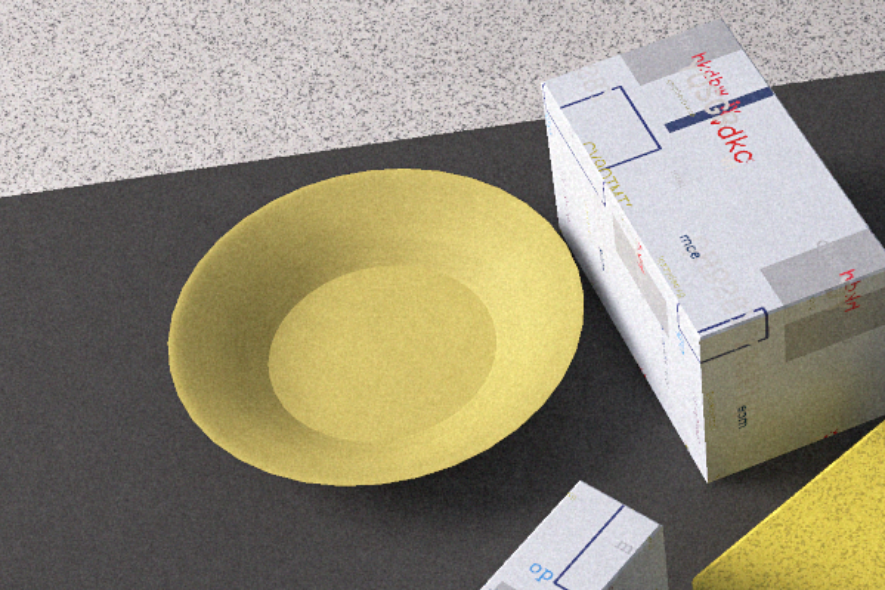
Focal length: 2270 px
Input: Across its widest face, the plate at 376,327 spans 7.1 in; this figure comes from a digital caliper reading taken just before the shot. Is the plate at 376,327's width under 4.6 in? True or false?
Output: False.
